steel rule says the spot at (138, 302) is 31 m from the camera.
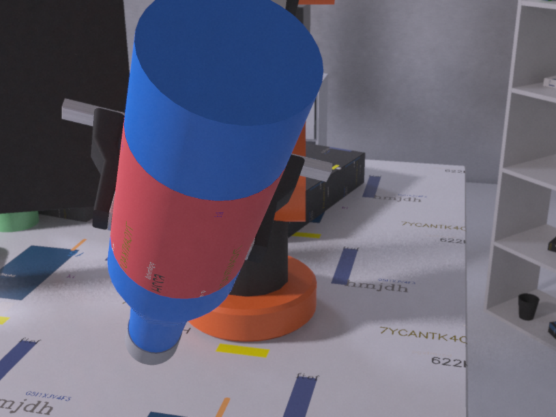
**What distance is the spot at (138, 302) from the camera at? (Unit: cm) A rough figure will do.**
31 m can't be right. It looks like about 31 centimetres.

